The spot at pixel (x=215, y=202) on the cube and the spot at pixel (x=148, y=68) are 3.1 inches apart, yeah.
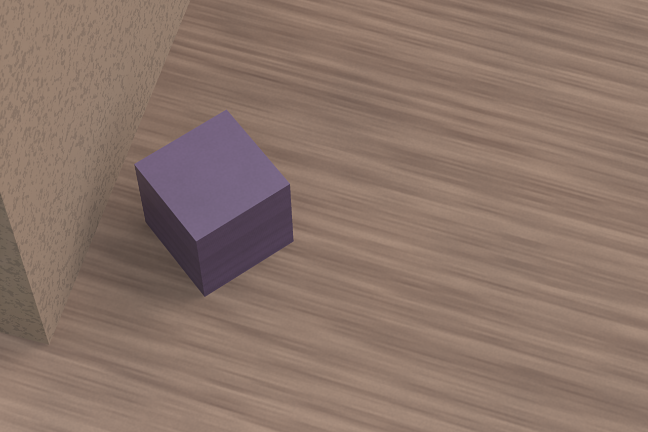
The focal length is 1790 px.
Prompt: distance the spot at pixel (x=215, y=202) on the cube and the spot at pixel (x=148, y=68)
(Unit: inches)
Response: 3.1

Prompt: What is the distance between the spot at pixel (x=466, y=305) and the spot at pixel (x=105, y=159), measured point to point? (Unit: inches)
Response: 5.2

